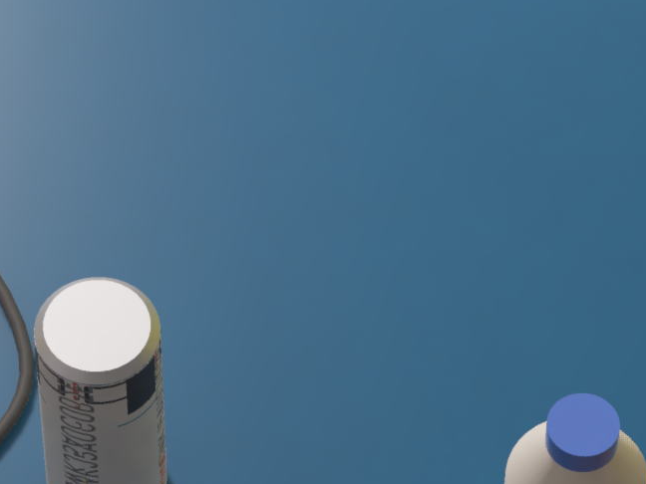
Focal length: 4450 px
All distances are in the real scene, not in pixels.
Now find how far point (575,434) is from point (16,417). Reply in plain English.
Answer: As the crow flies, point (16,417) to point (575,434) is 0.29 meters.
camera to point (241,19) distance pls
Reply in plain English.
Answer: The depth at point (241,19) is 2.11 meters.
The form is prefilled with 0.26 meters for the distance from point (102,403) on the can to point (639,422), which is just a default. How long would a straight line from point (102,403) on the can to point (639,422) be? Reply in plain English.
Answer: A string stretched from point (102,403) on the can to point (639,422) would measure 0.27 meters.
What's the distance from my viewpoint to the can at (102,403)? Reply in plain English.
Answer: The distance between the lens and the can at (102,403) is 1.86 meters.
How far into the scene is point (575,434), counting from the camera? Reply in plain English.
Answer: The depth at point (575,434) is 1.82 meters.
